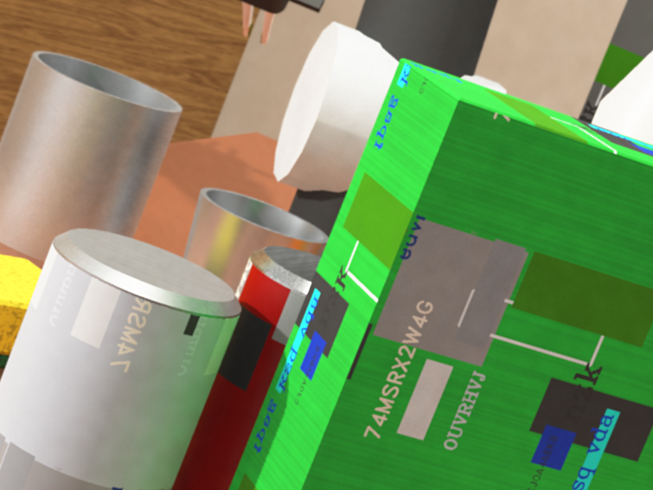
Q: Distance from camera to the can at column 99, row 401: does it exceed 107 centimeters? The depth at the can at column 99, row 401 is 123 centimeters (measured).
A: Yes
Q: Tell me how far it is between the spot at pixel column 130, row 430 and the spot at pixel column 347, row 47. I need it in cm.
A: 62 centimeters
